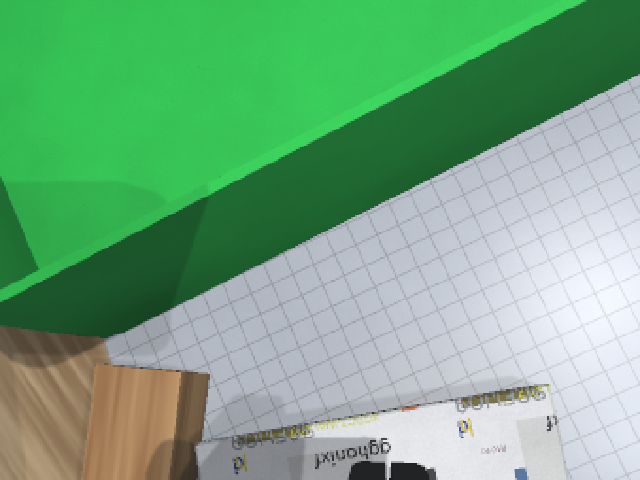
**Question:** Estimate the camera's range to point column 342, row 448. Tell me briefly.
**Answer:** About 23.4 centimetres.

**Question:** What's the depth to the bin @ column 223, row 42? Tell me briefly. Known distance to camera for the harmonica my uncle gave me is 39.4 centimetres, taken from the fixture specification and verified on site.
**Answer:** That's 29.8 centimetres.

